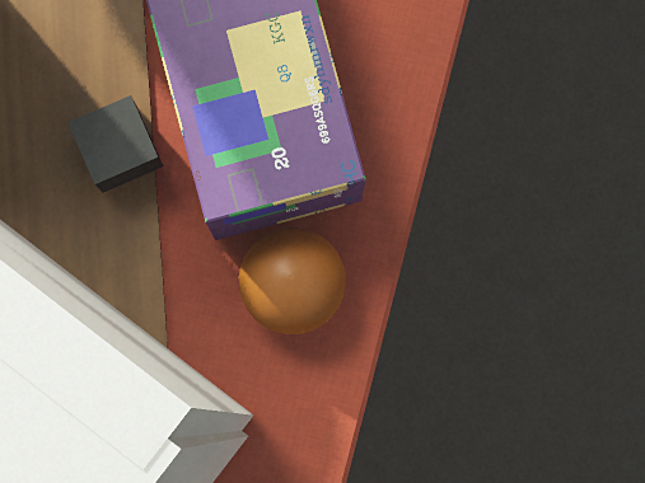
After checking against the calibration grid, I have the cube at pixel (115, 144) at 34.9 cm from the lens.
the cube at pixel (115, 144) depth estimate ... 34.9 cm
